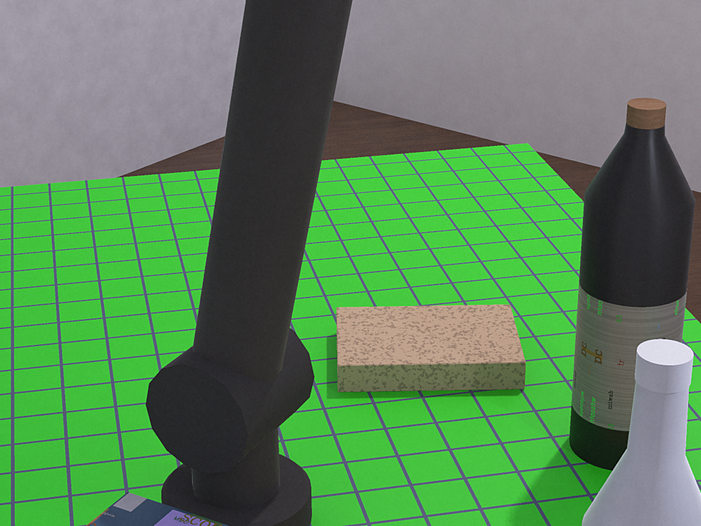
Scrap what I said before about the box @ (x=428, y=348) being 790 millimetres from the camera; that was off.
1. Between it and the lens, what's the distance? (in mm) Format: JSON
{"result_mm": 1374}
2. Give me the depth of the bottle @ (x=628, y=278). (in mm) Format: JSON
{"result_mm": 1158}
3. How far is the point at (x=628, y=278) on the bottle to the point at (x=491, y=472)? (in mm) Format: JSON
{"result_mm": 207}
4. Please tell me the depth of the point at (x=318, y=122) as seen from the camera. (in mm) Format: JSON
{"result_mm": 980}
